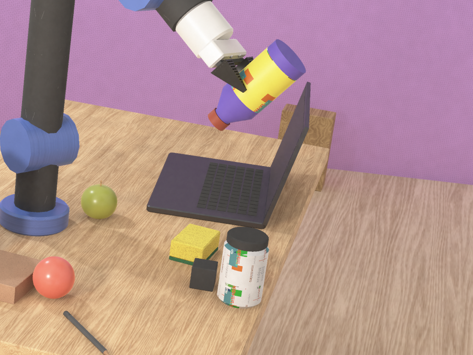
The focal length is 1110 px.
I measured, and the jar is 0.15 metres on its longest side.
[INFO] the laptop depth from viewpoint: 2.64 metres
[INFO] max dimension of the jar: 0.15 metres
